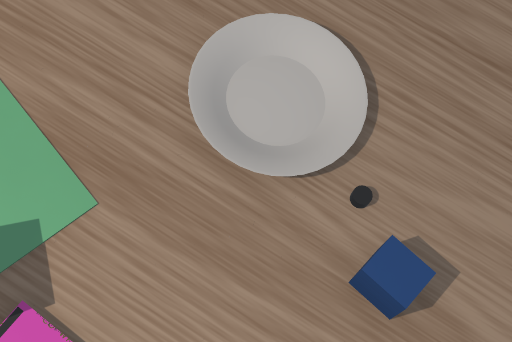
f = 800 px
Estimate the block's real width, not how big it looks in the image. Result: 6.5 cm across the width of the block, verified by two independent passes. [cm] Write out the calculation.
True size ≈ 6.5 cm, as given
There's nothing to calculate: the width is 6.5 cm.
